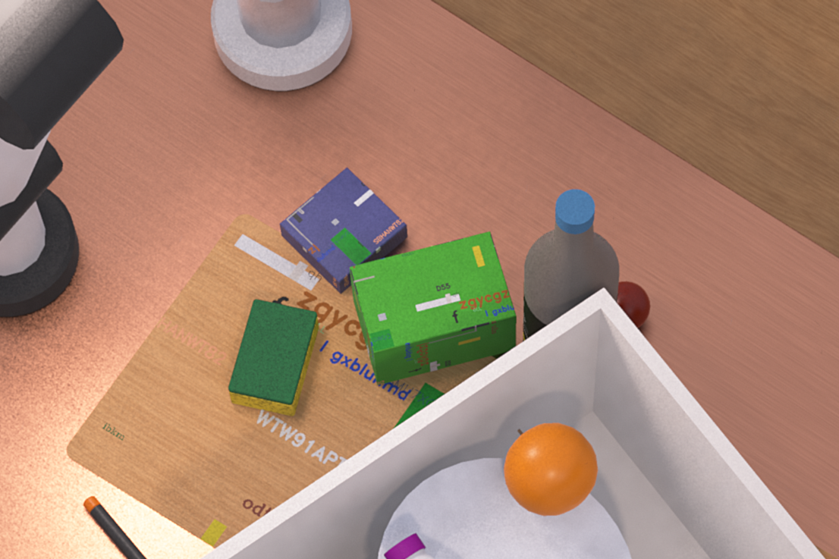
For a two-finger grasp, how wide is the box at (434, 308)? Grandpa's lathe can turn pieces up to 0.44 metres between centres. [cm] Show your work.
Depth ≈ 240.5 cm
Opposite edges: (361, 326), (507, 288)
Span in pixels = √((507 - 361)² + (326 - 288)²) = 151 px
Focal length ≈ 2880 px
Real span = depth · span in pixels / focal length = 240.5 · 151 / 2880 = 12.6 cm
